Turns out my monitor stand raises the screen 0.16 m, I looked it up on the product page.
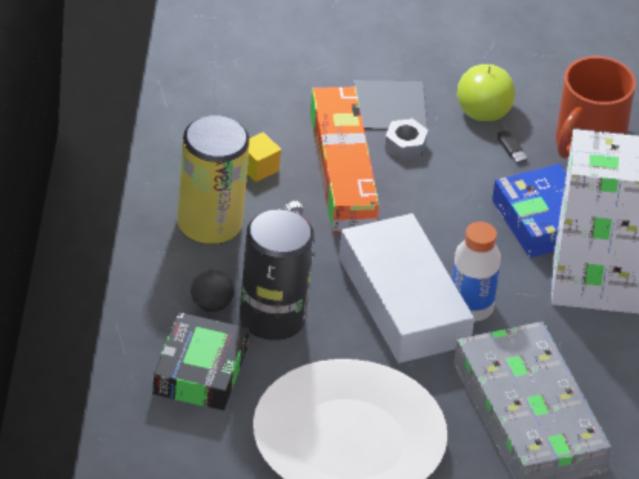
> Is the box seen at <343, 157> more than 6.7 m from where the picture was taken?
Nope
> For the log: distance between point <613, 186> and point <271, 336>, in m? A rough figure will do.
Approx. 0.4 m
